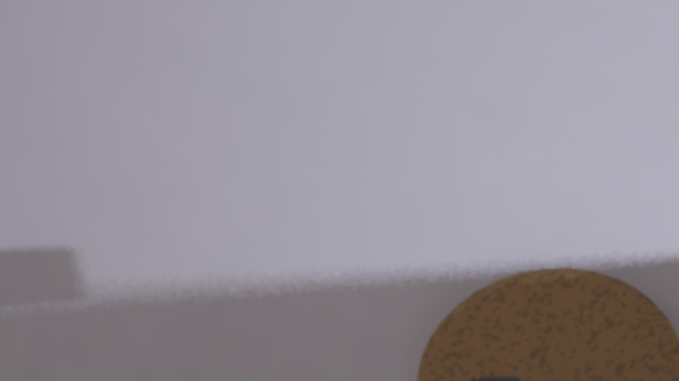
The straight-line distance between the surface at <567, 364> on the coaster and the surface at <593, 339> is 1.2 cm.
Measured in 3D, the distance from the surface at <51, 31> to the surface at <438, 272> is 12.9 cm.
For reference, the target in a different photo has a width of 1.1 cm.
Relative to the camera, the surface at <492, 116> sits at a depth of 19.6 cm.
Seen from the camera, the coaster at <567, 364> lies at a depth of 22.1 cm.
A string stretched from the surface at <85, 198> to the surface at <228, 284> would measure 4.9 cm.
